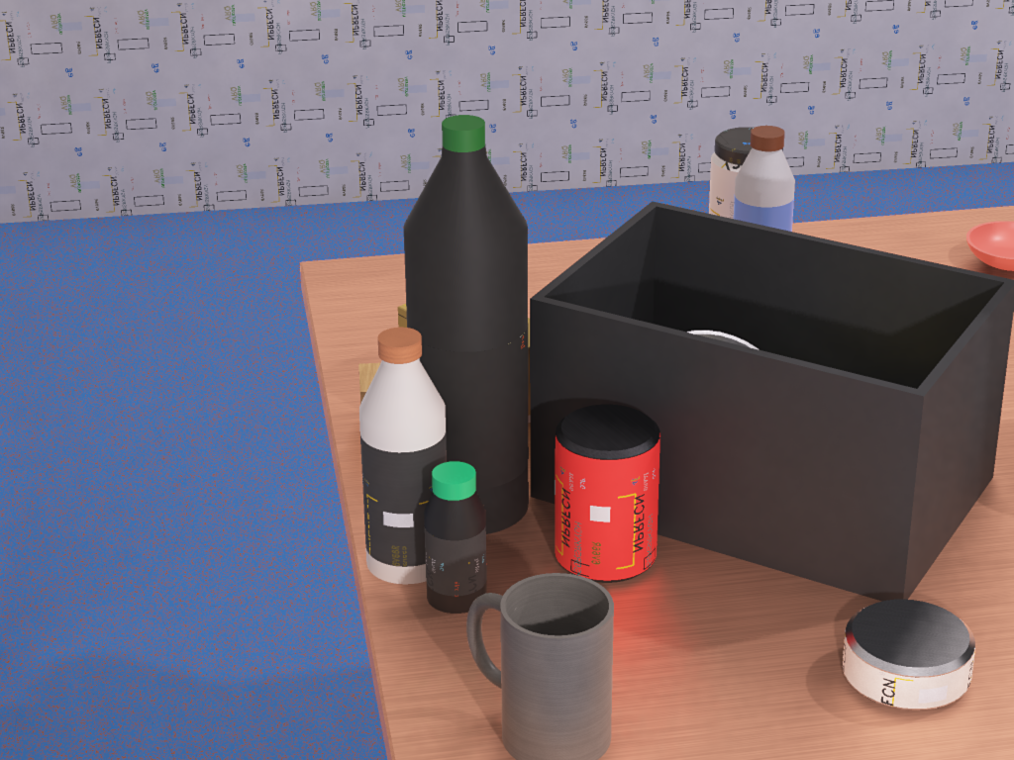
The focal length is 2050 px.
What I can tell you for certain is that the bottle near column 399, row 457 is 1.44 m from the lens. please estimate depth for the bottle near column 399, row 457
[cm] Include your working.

Depth = 144.0 cm (given)
So the depth is 144.0 cm.
